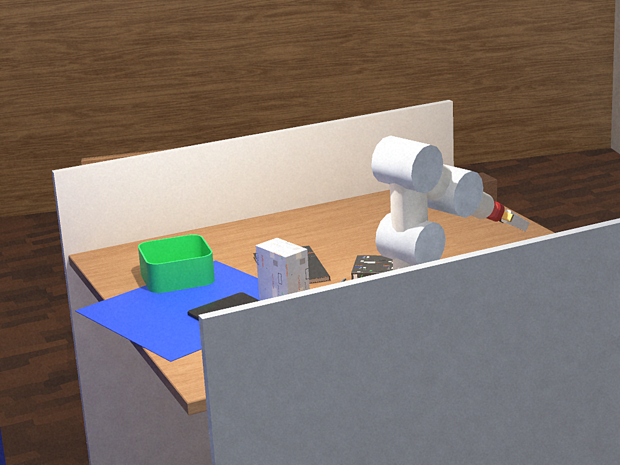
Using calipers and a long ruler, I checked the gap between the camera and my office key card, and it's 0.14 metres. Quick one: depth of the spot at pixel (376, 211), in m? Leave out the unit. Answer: 3.5
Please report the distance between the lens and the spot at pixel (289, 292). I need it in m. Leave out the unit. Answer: 2.8
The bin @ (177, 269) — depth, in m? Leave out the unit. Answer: 3
